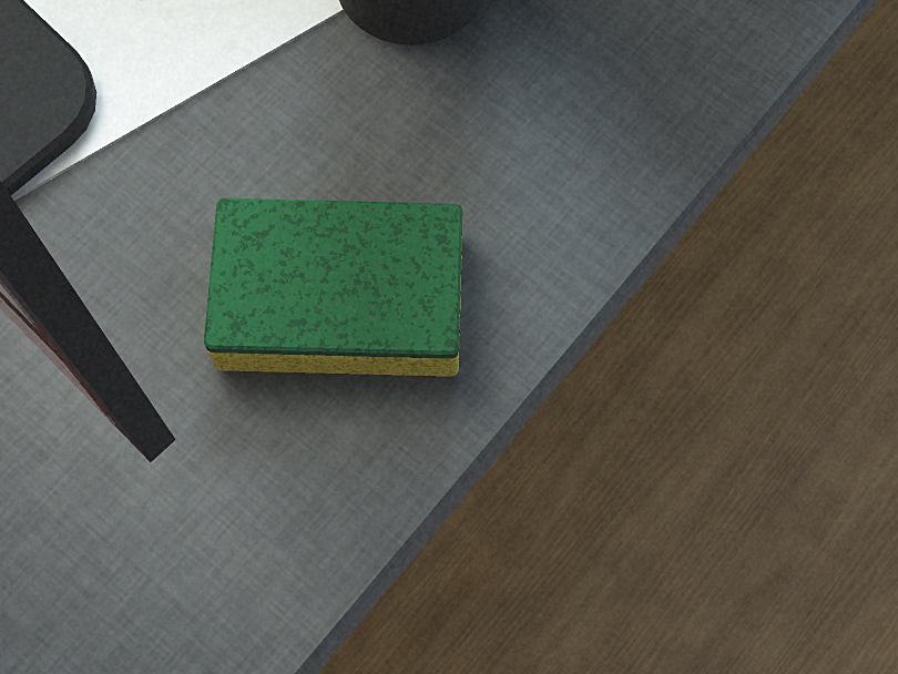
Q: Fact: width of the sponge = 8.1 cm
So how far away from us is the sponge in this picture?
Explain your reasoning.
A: Actual size = 8.1 cm (given)
Edge pixels: (331, 373), (335, 201)
Apparent size = sqrt((335 - 331)**2 + (373 - 201)**2) = 172 px
Focal length ~ 1450 px
Depth = focal length * actual size / apparent size = 1450 * 8.1 / 172 = 68.3 cm
